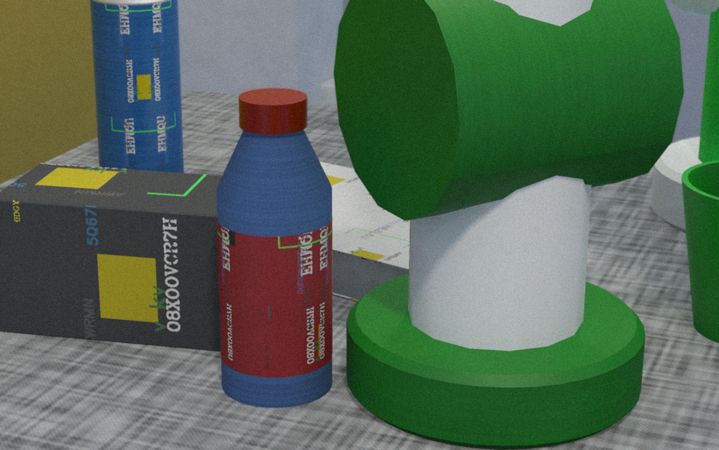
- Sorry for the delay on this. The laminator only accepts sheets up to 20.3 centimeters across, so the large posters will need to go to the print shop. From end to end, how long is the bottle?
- 14.2 centimeters, roughly.
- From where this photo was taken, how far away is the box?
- It's roughly 71.9 centimeters from the lens.
